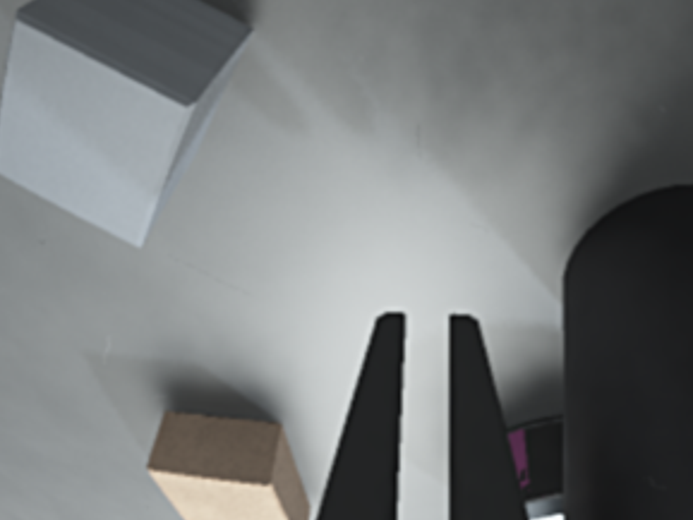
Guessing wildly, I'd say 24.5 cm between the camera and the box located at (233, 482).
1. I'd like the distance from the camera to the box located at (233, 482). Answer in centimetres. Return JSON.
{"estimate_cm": 17.6}
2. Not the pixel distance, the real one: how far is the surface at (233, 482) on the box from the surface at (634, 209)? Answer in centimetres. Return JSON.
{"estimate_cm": 14.2}
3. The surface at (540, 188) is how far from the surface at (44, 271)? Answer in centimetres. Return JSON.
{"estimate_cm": 13.8}
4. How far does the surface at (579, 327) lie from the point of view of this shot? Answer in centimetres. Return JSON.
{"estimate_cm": 11}
